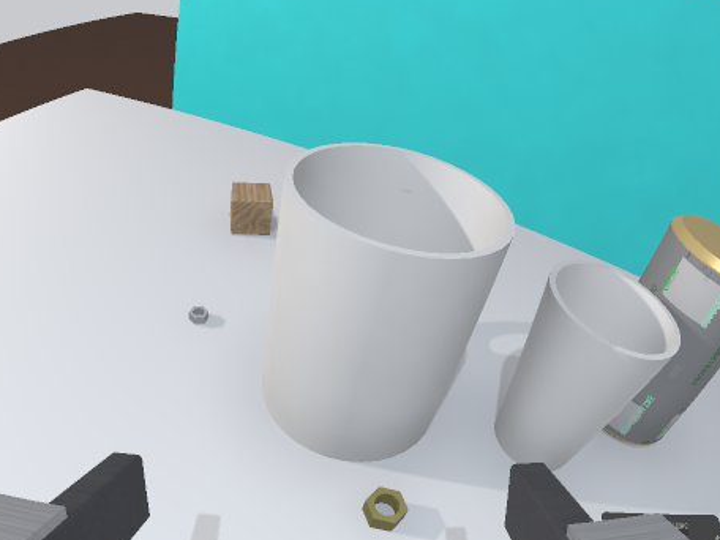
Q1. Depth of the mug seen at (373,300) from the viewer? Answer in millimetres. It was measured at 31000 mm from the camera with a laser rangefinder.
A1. About 169 mm, going by the photo. Is 31000 mm a typo?

